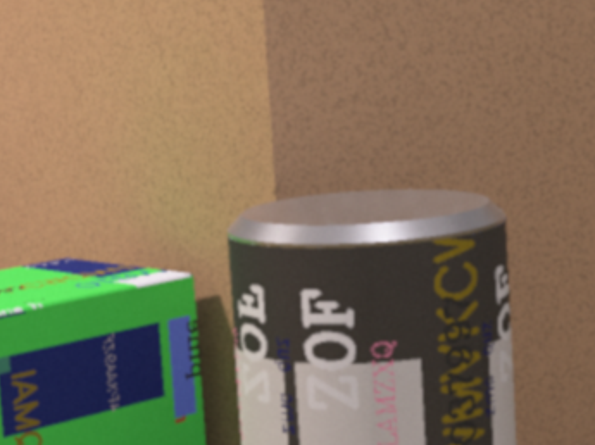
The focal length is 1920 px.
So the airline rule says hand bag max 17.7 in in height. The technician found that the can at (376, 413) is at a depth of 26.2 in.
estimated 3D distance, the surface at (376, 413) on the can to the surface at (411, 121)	7.1 in
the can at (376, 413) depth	26.2 in
